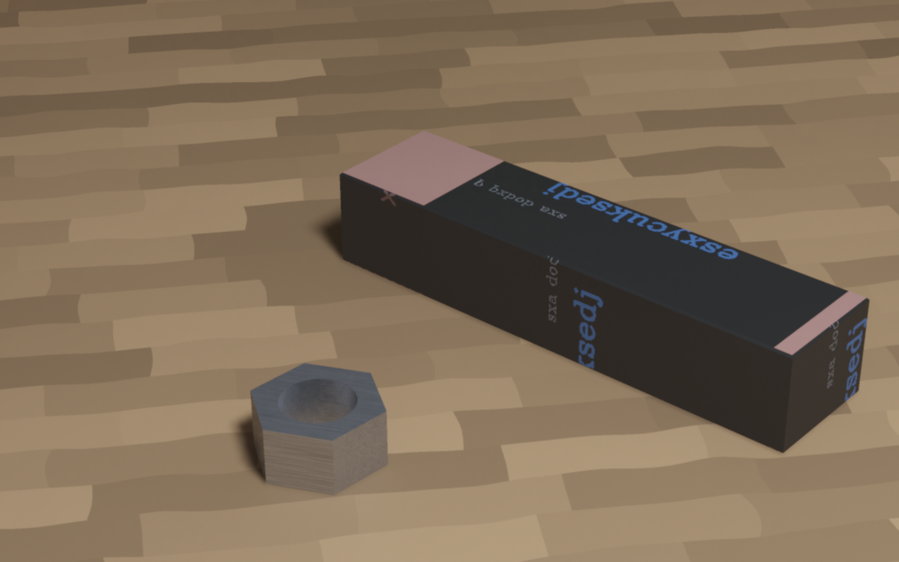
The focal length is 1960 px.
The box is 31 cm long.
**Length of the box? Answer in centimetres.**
31 cm

